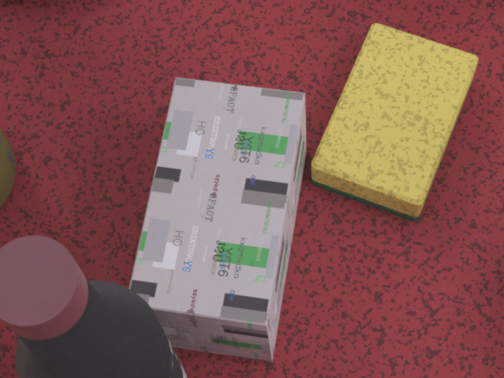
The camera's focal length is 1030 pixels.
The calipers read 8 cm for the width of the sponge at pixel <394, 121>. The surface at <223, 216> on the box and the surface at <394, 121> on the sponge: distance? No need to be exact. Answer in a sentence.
A string stretched from the surface at <223, 216> on the box to the surface at <394, 121> on the sponge would measure 15 cm.
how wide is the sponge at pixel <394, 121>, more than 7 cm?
yep
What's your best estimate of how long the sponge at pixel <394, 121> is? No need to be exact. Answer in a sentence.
The true length of the sponge at pixel <394, 121>, not its pixel size, is 13 cm.
